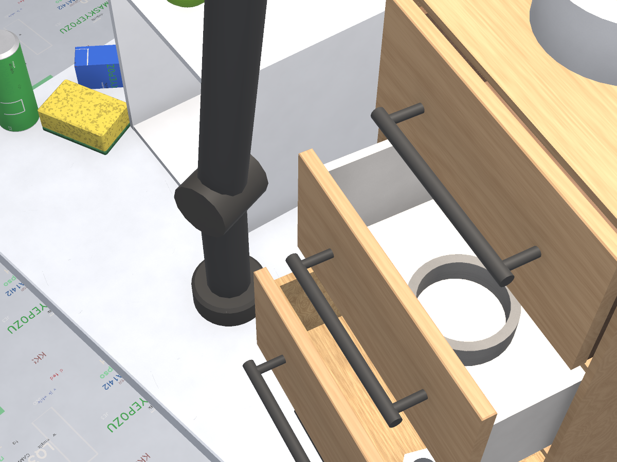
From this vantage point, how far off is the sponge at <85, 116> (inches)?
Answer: About 51 inches.
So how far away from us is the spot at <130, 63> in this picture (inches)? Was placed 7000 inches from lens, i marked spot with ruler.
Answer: I think there's been a mix-up: it looks like 49.1 inches, not 7000 inches.
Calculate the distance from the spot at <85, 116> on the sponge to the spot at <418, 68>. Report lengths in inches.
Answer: About 27.2 inches.
